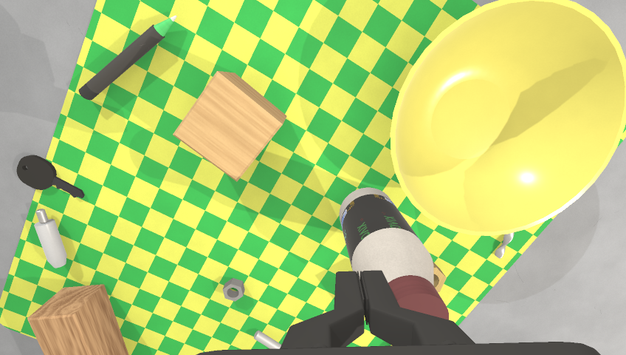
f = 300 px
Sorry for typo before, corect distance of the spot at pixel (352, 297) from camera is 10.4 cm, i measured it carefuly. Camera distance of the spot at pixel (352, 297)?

10.4 cm from the camera.

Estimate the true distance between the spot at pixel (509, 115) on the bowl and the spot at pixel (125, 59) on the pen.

Straight line: 25 cm.

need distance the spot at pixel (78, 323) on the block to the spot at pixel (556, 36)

I get 35.3 cm.

